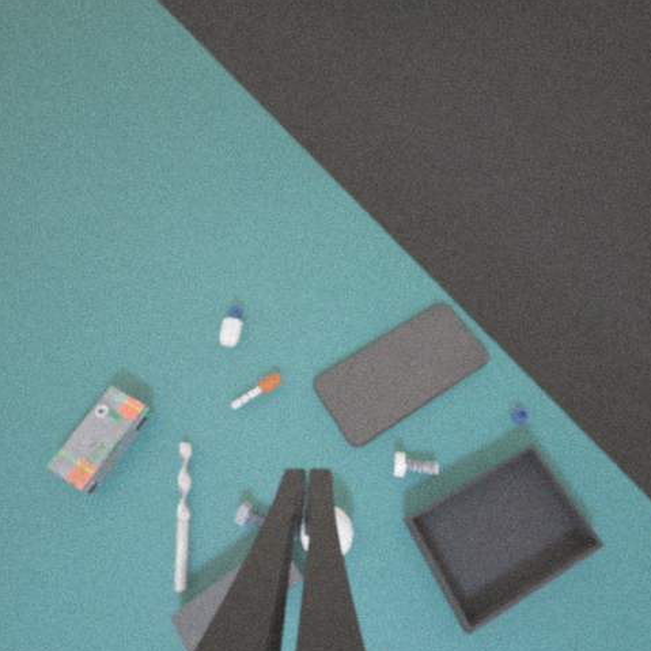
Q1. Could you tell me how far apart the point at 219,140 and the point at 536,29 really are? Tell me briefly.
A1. About 1.577 meters apart.

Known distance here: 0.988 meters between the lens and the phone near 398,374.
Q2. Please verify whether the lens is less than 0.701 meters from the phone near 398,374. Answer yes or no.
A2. No.

